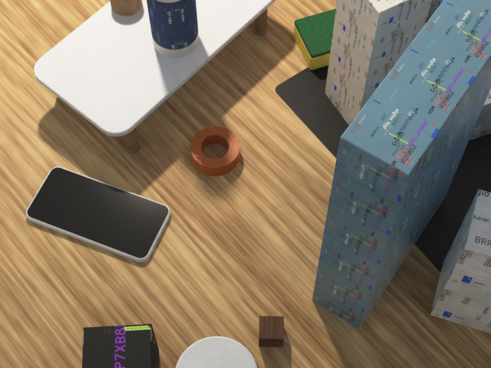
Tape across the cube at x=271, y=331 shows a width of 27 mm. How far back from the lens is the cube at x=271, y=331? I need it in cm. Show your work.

Real size = 2.7 cm (given)
Edge pixels: (259, 331), (283, 331)
Size in pixels = 283 - 259 = 24 px
Focal length ~ 850 px
Distance from the camera = focal length * real size / size in pixels = 850 * 2.7 / 24 = 95.6 cm
